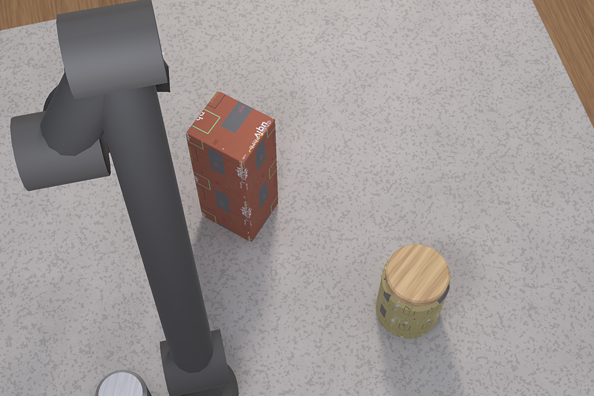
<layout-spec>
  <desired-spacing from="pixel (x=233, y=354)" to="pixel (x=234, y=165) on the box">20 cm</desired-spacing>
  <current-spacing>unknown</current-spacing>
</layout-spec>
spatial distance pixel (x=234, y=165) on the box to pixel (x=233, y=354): 24.2 cm
